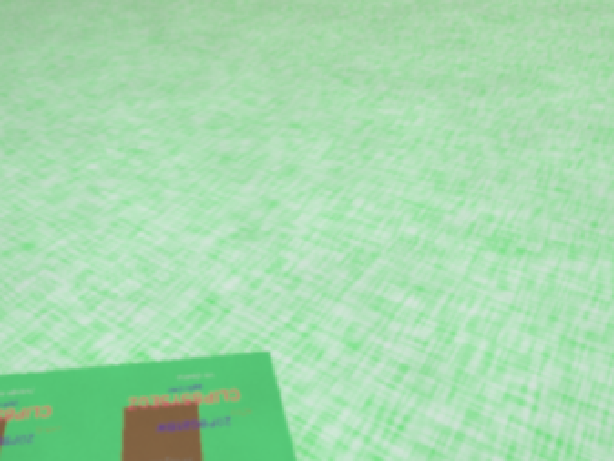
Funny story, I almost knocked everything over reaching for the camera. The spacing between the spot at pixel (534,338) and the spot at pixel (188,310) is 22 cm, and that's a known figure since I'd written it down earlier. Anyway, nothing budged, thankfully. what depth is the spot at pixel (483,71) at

The depth is 76.4 cm.

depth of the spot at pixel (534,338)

Depth: 36.7 cm.

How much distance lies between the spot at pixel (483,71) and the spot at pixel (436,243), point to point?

40.2 cm

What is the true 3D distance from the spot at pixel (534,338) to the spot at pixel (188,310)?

The answer is 22 cm.

